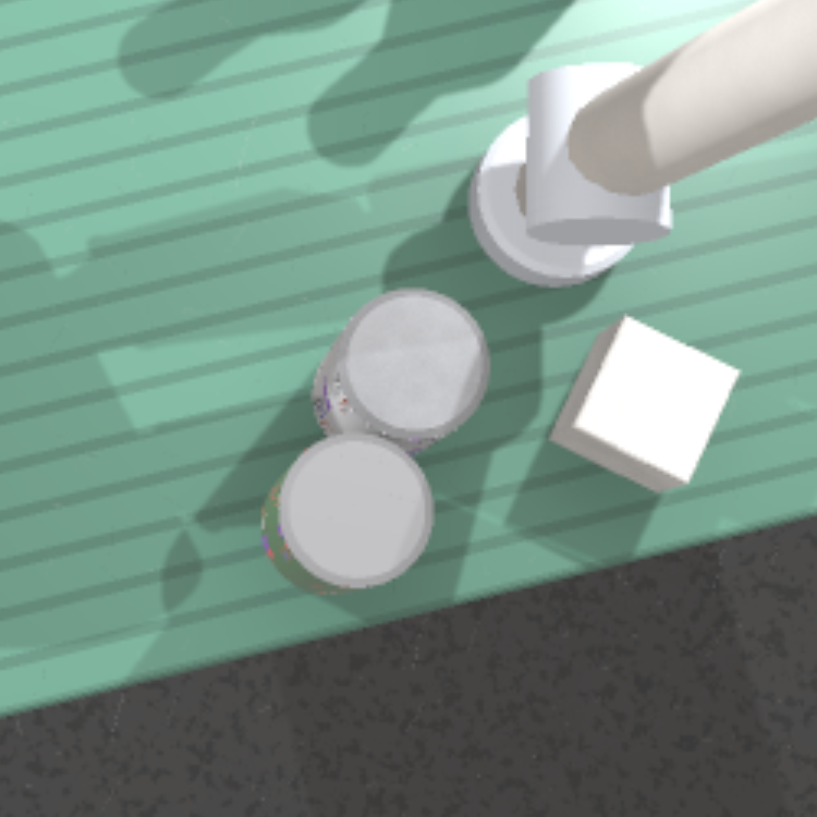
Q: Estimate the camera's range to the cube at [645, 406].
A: About 37.7 inches
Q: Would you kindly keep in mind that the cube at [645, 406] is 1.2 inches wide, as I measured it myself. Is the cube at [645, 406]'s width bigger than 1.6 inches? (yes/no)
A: No
